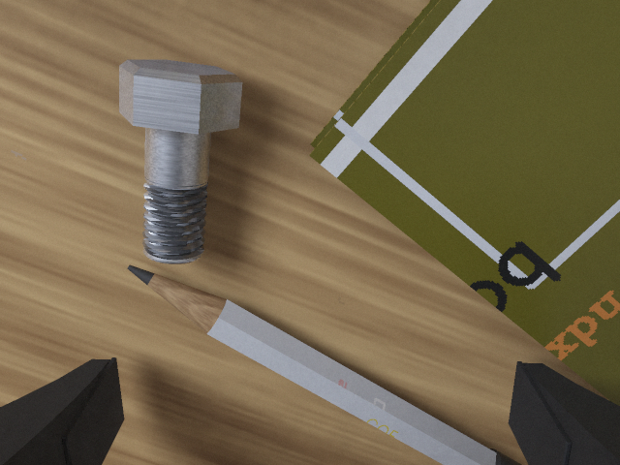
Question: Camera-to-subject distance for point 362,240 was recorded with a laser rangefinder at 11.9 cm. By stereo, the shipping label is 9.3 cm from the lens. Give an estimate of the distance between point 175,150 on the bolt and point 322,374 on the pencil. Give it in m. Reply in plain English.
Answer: 0.057 m

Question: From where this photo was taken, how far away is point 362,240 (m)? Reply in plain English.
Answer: Depth: 0.119 m.

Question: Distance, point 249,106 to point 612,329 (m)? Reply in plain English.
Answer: I get 0.086 m.

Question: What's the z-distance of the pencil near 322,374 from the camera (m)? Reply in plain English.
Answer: It's 0.121 m away.

